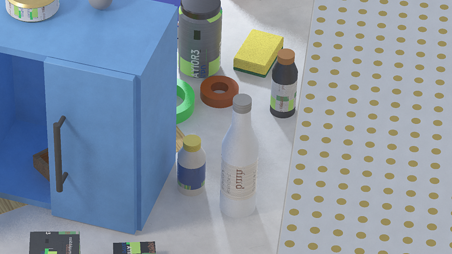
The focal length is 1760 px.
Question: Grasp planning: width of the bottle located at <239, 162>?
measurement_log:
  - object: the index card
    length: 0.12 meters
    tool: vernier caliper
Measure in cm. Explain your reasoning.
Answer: Depth ≈ 283.2 cm
Edge pixels: (221, 154), (258, 156)
Size in the image = √((258 − 221)² + (156 − 154)²) = 37 px
True size = depth × size in the image / focal length = 283.2 × 37 / 1760 = 6.0 cm
